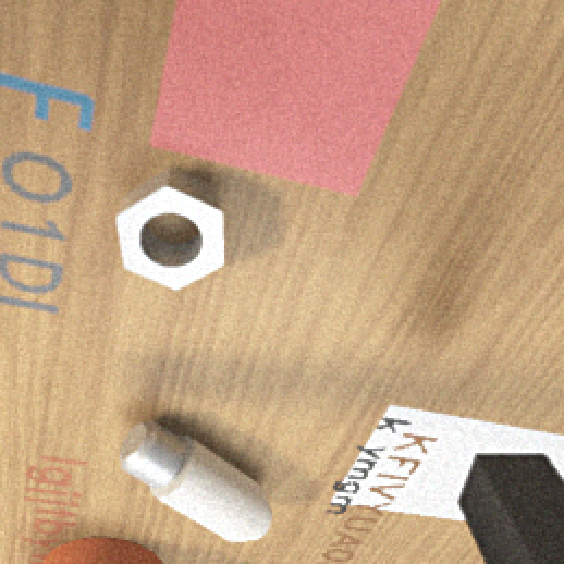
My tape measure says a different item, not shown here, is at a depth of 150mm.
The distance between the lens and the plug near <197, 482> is 129mm.
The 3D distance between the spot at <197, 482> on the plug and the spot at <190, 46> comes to 103mm.
